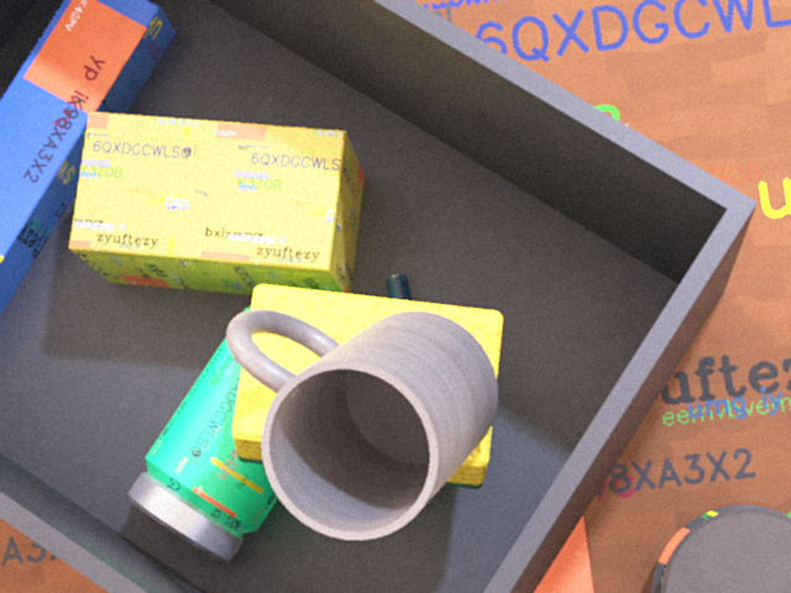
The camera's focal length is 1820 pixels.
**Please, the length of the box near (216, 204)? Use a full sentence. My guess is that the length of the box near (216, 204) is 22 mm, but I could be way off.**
The true length of the box near (216, 204), not its pixel size, is 135 mm.

